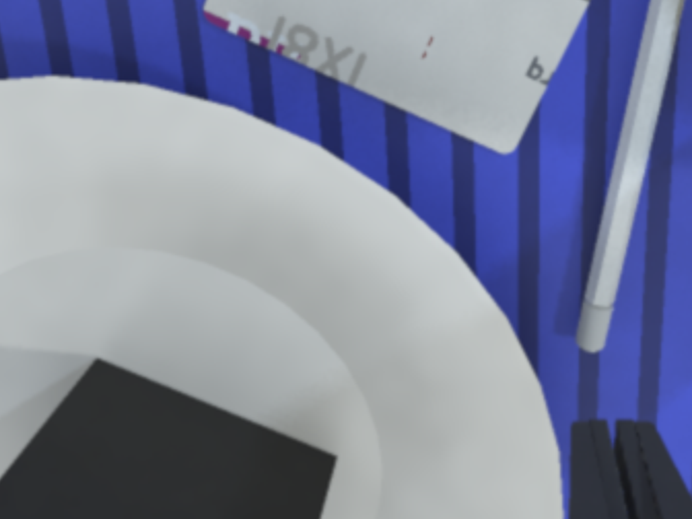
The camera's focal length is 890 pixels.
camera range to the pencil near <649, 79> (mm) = 206
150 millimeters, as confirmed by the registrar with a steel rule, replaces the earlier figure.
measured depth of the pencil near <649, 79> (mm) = 150
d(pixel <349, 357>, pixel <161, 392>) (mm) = 39
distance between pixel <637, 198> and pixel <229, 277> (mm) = 81
